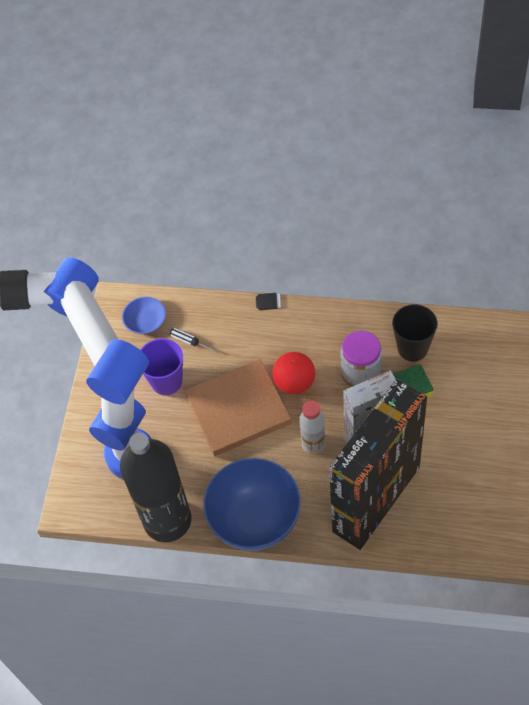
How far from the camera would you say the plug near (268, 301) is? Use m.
about 2.28 m

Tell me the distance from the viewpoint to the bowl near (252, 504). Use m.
about 2.06 m

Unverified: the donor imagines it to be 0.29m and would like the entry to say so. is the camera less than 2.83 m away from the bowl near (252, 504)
yes

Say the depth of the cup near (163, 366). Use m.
about 2.21 m

